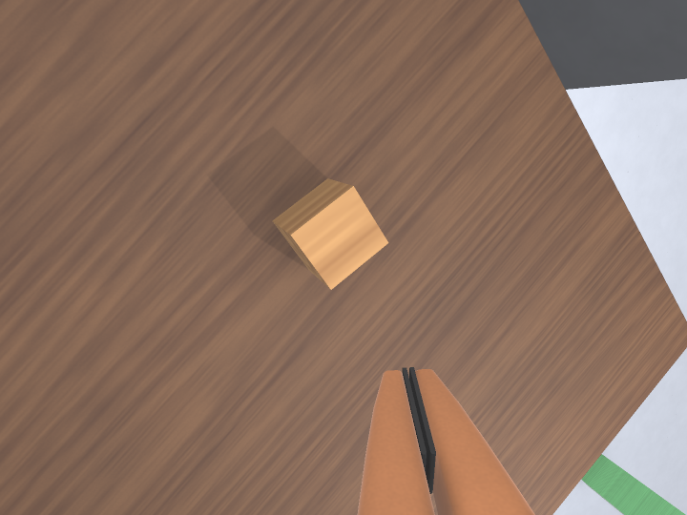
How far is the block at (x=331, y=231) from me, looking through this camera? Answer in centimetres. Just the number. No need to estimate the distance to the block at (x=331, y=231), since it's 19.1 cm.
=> 19.1
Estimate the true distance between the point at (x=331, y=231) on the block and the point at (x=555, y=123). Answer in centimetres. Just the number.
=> 16.4
